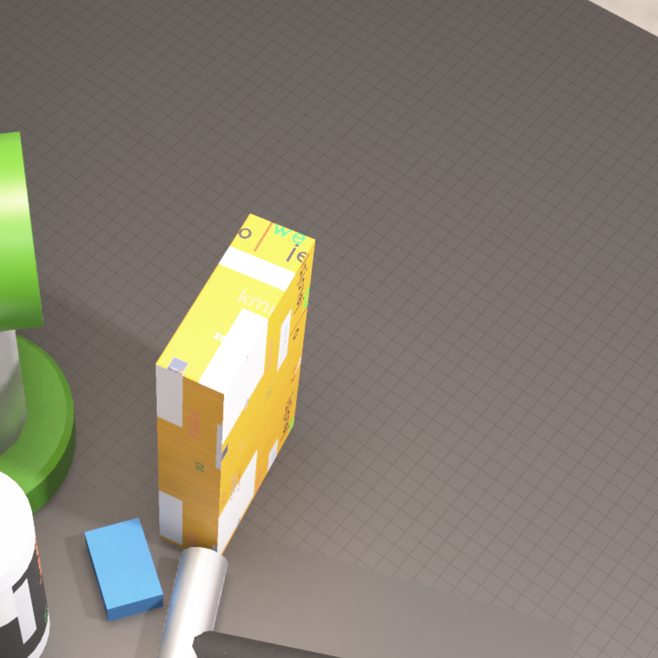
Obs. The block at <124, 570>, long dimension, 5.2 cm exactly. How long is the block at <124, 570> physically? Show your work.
Actual size ≈ 5.2 cm, as given
So the length is 5.2 cm.
